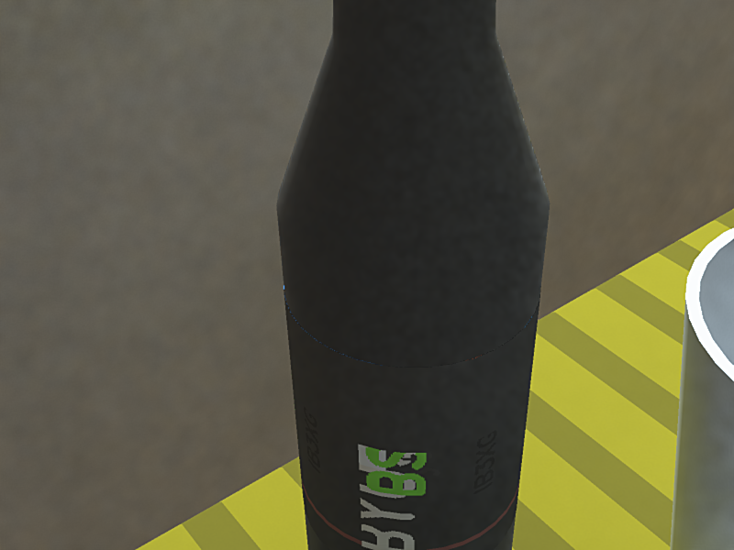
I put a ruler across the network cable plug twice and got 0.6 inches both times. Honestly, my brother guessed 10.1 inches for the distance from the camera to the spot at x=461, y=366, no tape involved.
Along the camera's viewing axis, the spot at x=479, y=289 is 8 inches out.
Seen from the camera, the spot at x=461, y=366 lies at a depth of 8.5 inches.
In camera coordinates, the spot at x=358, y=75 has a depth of 7.5 inches.
